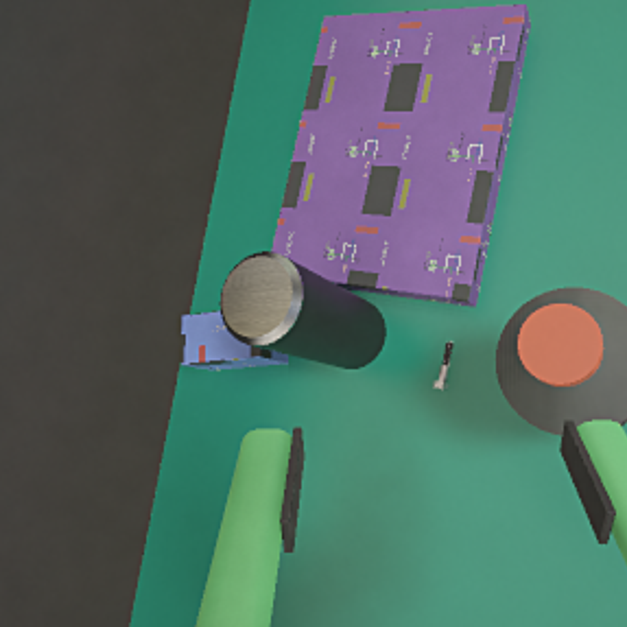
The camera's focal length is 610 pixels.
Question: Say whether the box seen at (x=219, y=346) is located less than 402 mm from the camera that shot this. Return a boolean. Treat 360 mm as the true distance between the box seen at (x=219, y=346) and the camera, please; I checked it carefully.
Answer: True.

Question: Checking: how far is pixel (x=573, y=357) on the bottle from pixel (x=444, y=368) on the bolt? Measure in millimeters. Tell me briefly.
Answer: 155 mm

